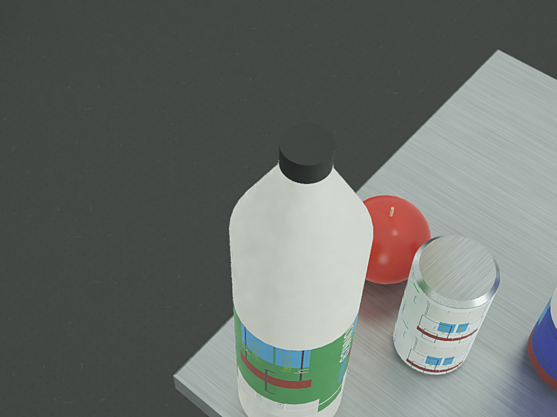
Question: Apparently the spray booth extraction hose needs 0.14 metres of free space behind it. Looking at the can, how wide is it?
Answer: 0.064 metres

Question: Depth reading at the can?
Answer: 0.595 metres

